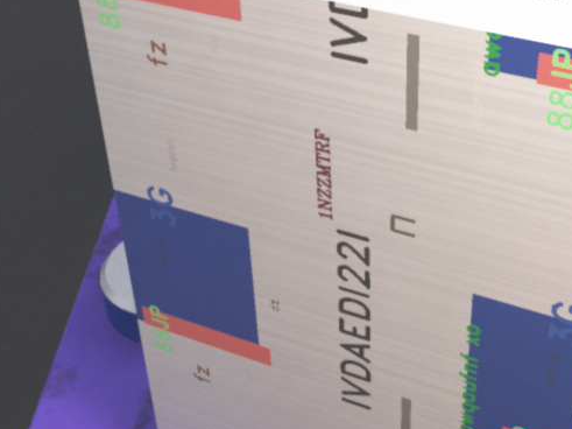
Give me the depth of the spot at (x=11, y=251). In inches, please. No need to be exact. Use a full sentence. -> The distance between the lens and the spot at (x=11, y=251) is 71 inches.
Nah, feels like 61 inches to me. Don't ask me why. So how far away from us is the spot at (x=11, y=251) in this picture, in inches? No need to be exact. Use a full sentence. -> The camera sees the spot at (x=11, y=251) at a depth of 71 inches.
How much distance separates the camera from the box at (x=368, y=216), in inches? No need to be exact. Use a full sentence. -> The box at (x=368, y=216) has a depth from the camera of 16 inches.
